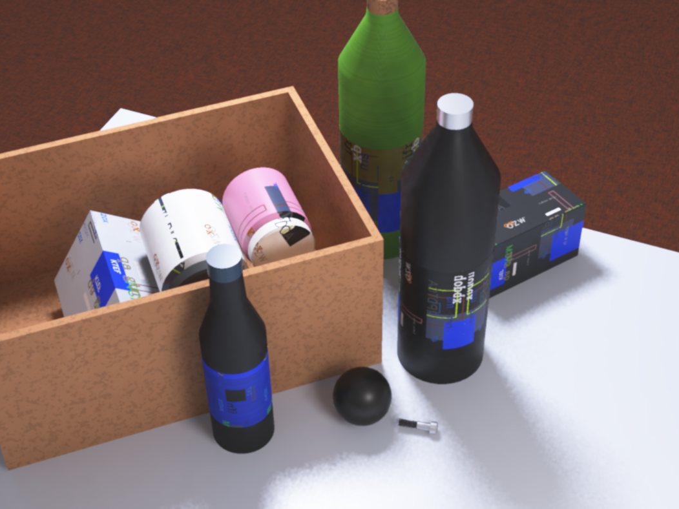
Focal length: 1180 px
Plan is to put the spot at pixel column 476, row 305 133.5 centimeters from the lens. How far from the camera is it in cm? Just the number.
111.2
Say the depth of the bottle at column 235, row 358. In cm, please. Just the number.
102.3
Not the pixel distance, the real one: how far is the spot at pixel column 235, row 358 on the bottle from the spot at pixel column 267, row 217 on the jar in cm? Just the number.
15.1
